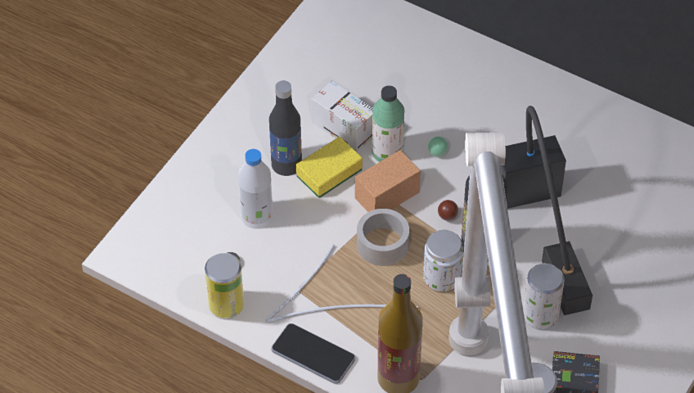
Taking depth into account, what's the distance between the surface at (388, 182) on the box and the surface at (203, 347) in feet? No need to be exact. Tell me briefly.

Looks like 3 ft.

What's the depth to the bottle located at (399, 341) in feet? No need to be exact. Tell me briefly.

Somewhere near 11 ft.

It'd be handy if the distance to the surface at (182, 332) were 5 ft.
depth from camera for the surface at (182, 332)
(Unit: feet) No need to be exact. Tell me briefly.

That's 14 ft.

